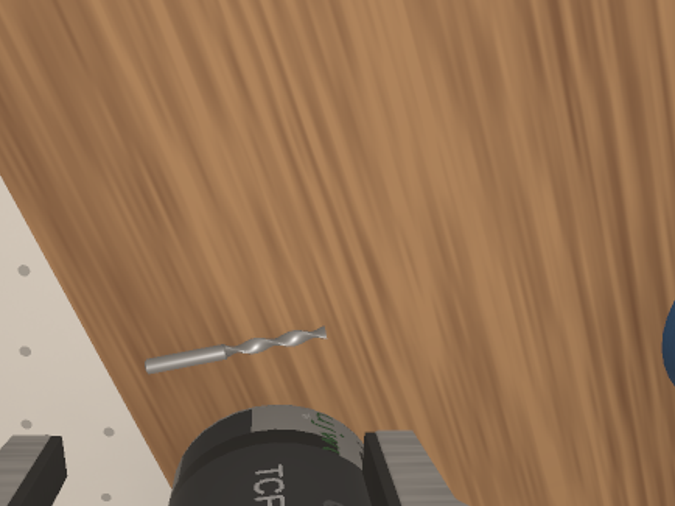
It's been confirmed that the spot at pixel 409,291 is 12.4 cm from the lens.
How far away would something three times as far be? 37.2 cm
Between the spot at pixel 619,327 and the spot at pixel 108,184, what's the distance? 12.1 cm
